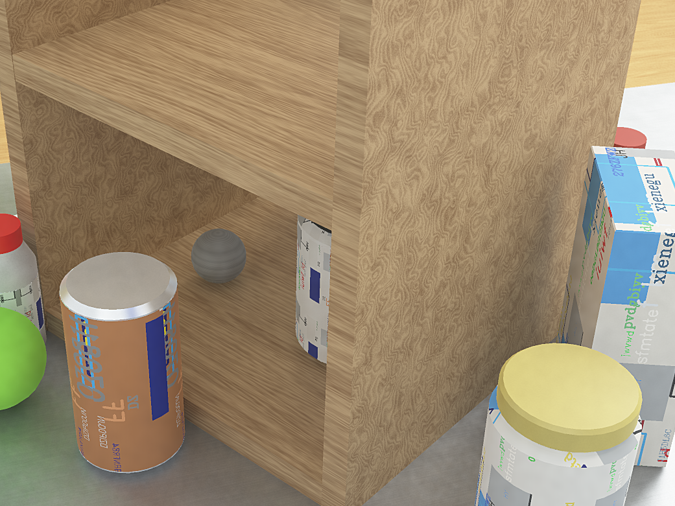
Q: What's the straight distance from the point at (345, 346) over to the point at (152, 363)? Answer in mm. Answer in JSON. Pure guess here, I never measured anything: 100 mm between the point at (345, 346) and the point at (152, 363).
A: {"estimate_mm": 121}
